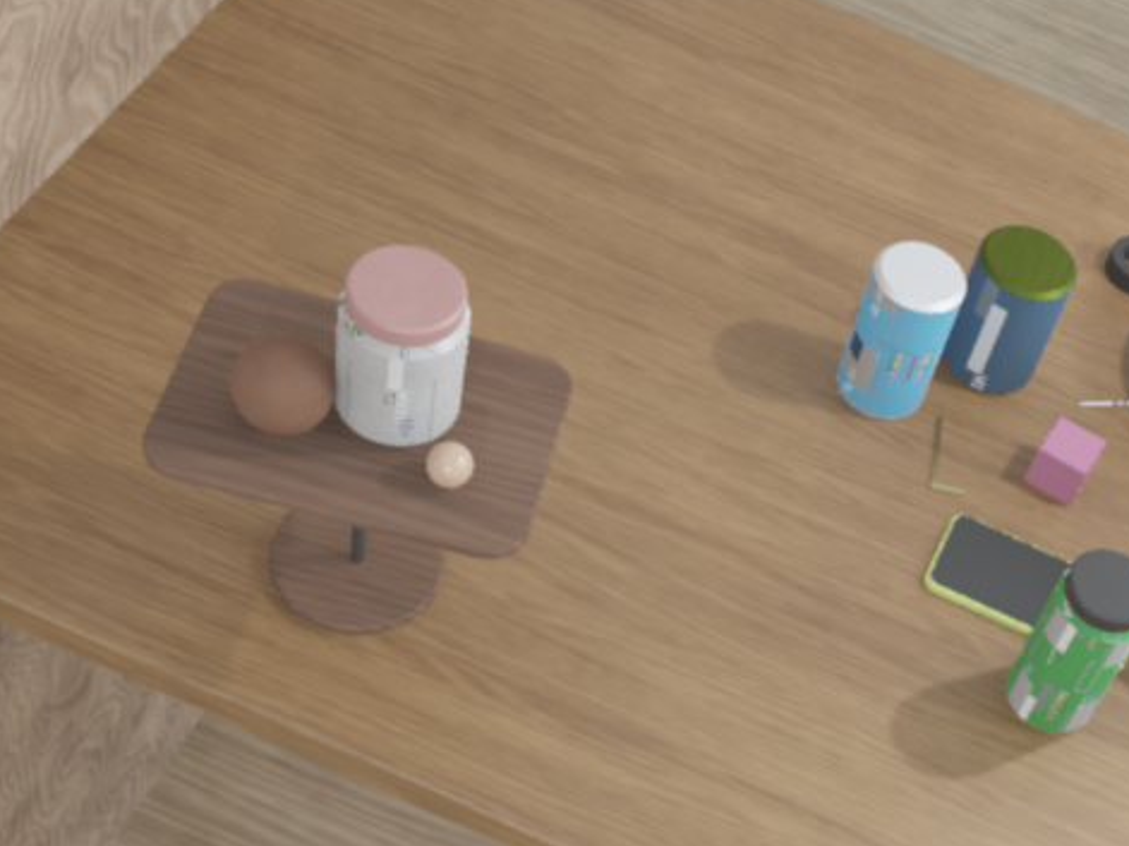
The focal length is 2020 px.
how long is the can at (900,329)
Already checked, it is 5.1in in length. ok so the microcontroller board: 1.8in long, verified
5.1in
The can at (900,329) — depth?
55.1in
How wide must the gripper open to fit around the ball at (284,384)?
2.2in
